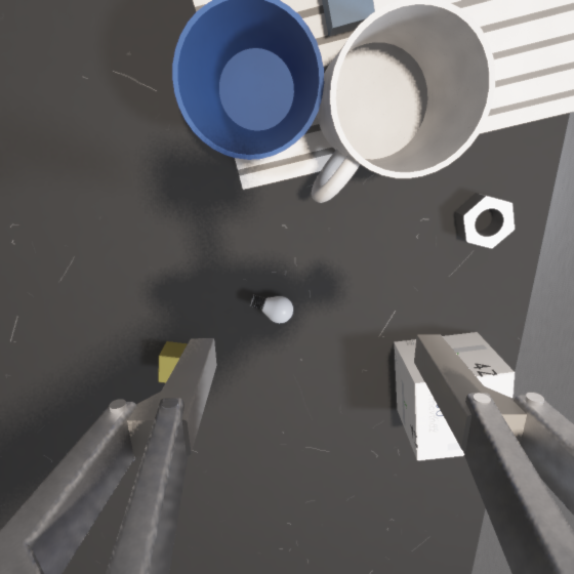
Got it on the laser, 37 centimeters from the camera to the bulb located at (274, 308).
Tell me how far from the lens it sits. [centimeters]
37 centimeters
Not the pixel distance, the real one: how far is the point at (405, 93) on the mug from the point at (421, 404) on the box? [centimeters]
25 centimeters
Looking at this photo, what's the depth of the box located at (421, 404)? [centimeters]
35 centimeters
